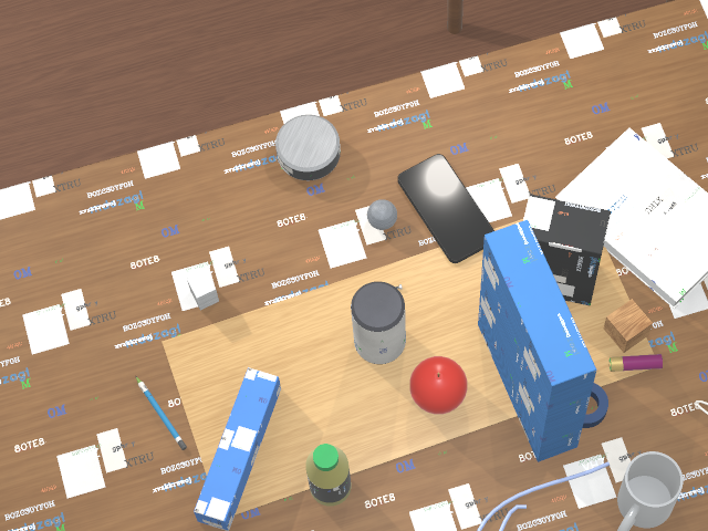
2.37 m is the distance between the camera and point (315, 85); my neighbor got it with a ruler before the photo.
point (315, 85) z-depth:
2.37 m
